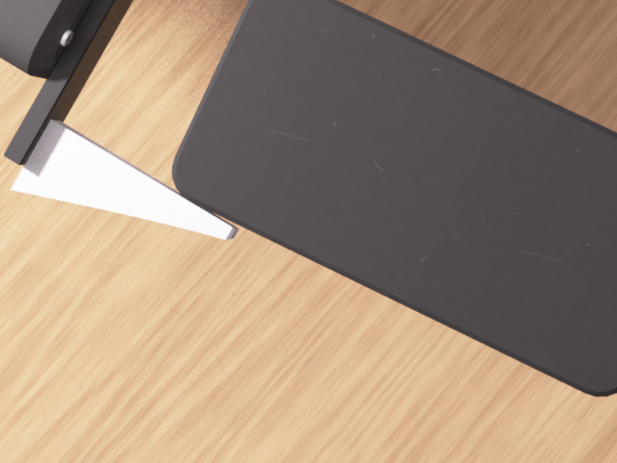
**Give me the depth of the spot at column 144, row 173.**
about 83 centimetres

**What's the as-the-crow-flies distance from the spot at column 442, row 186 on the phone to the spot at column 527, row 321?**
about 4.5 centimetres

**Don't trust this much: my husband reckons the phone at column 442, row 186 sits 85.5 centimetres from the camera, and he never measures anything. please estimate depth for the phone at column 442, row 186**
about 81.3 centimetres

